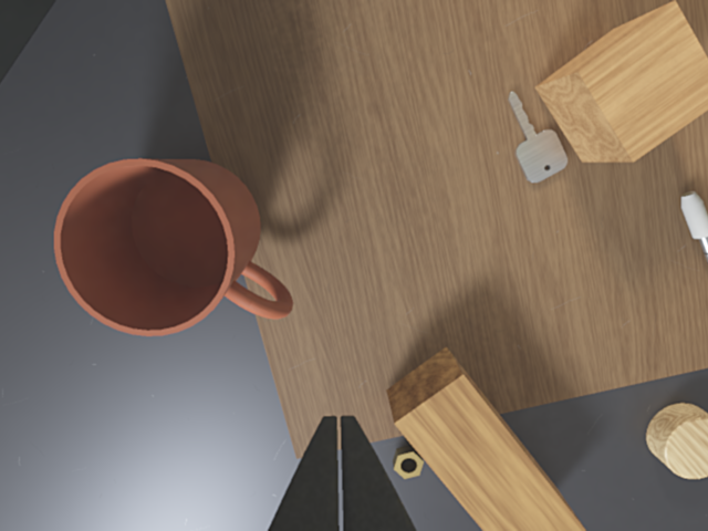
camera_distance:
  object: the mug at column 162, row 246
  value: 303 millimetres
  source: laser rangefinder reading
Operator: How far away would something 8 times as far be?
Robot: 2424 millimetres
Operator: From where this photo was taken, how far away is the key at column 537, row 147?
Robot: 302 millimetres
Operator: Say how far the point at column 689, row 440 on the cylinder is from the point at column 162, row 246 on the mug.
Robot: 347 millimetres
